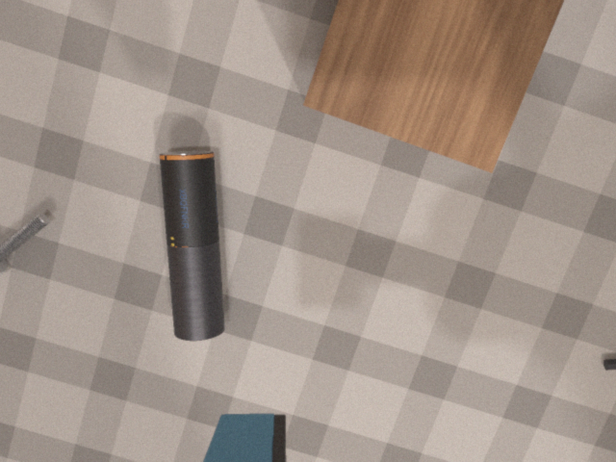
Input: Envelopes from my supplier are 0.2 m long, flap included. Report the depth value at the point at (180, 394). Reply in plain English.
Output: Maybe 0.224 m.
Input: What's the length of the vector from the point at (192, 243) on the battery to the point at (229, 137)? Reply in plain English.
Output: Just about 0.041 m.
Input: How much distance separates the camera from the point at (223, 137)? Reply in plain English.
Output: Estimated at 0.203 m.
